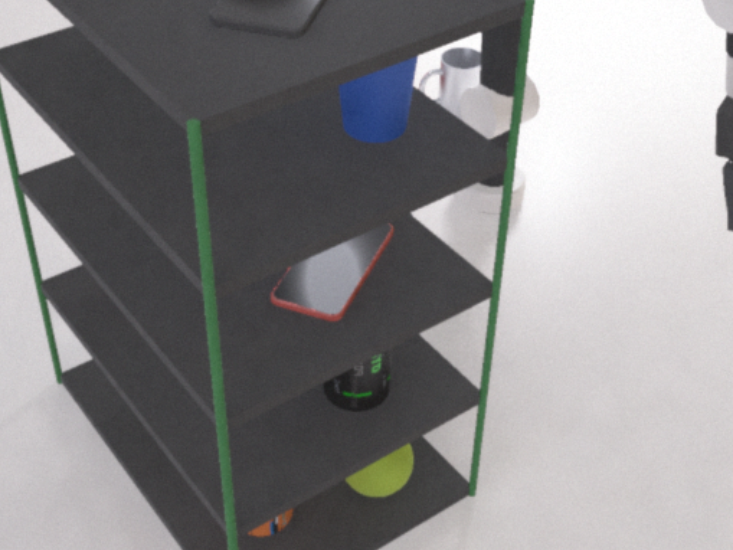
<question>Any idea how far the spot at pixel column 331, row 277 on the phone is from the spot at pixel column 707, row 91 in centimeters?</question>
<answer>107.4 cm</answer>
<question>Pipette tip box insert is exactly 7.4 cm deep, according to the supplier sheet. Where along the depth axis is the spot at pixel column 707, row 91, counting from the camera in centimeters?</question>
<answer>193.9 cm</answer>
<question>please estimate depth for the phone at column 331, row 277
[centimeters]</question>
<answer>109.5 cm</answer>
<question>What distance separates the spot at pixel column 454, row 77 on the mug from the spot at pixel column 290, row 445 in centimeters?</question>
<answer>84.3 cm</answer>
